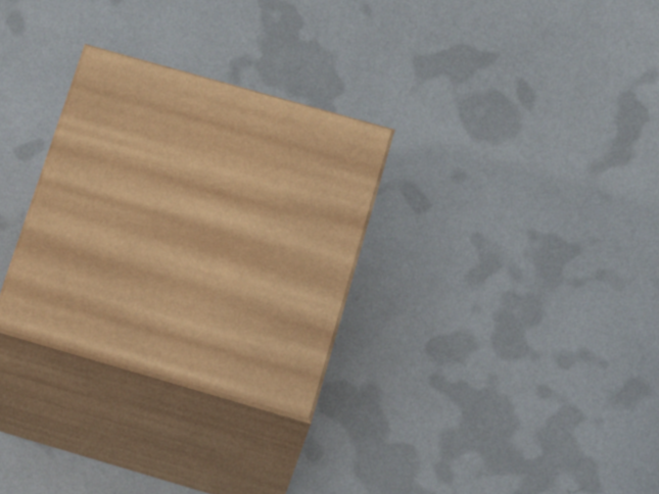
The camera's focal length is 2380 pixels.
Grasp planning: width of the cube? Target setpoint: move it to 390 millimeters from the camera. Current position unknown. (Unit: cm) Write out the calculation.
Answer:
Distance ~ 33.5 cm
Edge pixels: (21, 231), (339, 322)
Apparent size = sqrt((339 - 21)**2 + (322 - 231)**2) = 331 px
Real size = distance * apparent size / focal length = 33.5 * 331 / 2380 = 4.7 cm
